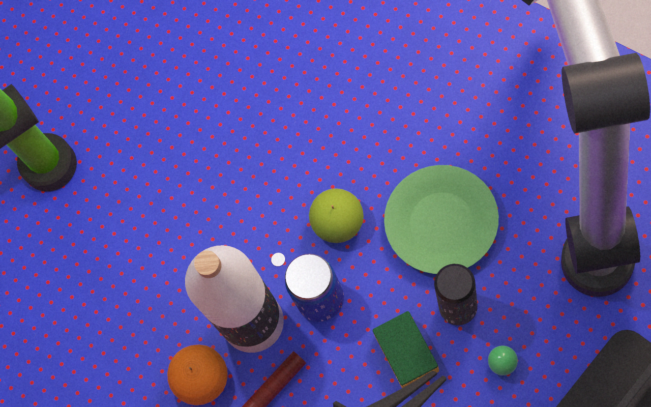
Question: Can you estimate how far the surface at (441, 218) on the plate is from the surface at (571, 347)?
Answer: Straight line: 0.8 ft.

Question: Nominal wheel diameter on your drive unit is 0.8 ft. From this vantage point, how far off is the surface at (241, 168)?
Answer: Estimated at 6.6 ft.

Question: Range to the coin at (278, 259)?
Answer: It's about 6.4 ft away.

